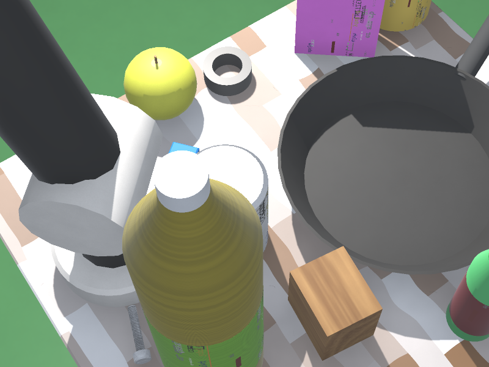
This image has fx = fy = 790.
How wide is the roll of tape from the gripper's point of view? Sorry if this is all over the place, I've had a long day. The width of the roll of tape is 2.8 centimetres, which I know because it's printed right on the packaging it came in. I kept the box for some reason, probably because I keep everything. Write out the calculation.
Physical size = 2.8 cm (given)
There's nothing to calculate: the width is 2.8 cm.
